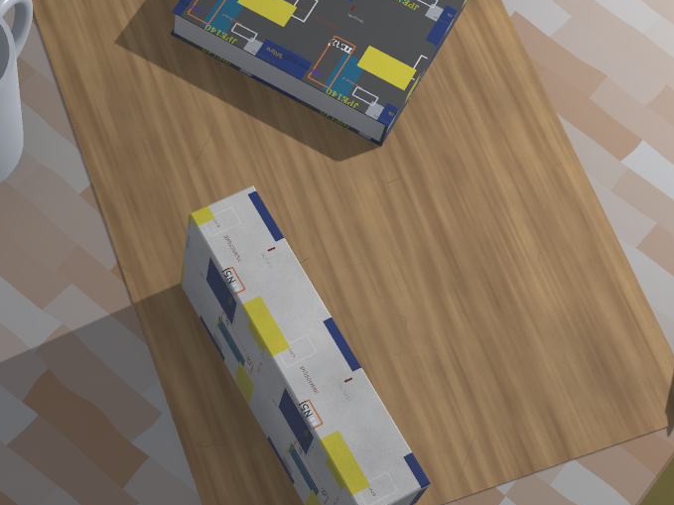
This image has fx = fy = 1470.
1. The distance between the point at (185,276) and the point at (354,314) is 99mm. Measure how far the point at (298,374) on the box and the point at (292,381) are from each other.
Approx. 5mm
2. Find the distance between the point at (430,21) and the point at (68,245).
Approx. 256mm
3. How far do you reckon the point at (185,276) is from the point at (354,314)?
99mm
